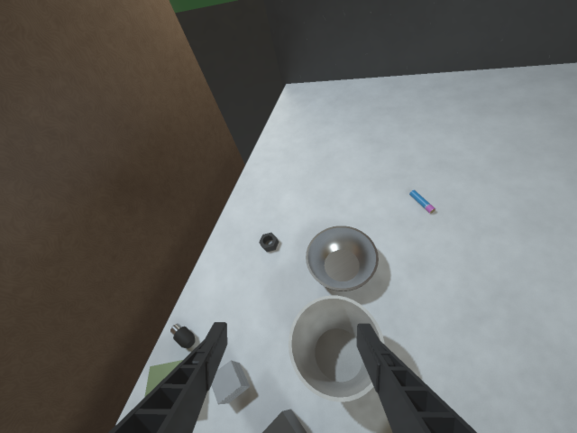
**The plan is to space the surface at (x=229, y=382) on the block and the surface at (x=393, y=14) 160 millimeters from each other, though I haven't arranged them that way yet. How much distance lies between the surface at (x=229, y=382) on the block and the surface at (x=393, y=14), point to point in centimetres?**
70.2

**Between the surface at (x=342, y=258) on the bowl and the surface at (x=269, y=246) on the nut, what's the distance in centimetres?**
11

